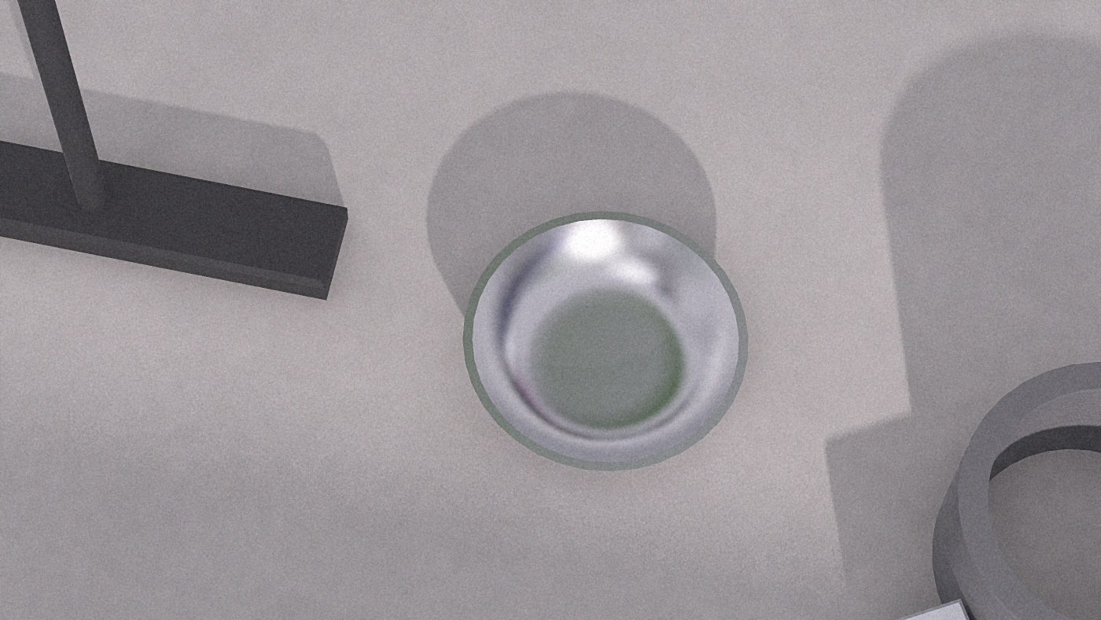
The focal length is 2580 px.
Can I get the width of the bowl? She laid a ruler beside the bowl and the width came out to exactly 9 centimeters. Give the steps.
Actual span = 9.0 cm, as given
Answer: 9.0 cm
